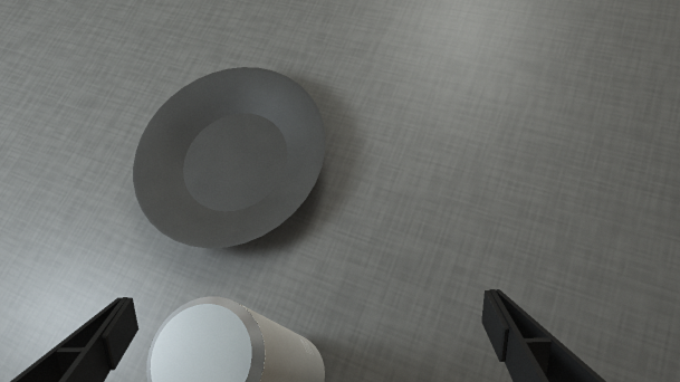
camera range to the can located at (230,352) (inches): 8.2
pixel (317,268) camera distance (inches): 14
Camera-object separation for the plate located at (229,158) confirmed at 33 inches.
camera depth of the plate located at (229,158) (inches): 33
